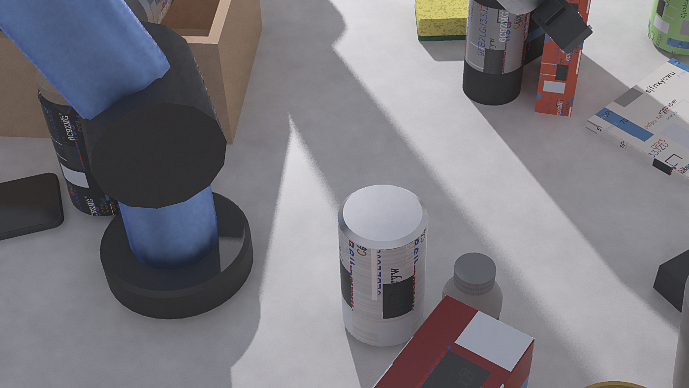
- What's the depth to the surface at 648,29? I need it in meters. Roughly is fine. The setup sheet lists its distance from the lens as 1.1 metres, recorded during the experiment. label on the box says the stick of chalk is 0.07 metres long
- 1.1 metres
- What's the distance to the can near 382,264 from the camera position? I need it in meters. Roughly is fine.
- 0.73 metres
